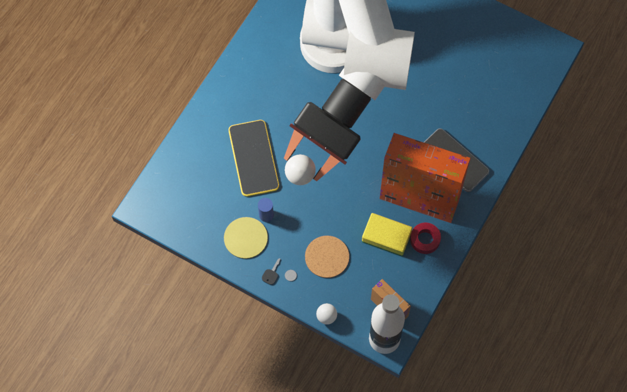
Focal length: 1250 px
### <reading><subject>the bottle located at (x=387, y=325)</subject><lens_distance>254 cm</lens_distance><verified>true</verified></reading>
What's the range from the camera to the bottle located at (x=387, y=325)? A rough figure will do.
The z-distance from the camera to the bottle located at (x=387, y=325) is 254 cm.

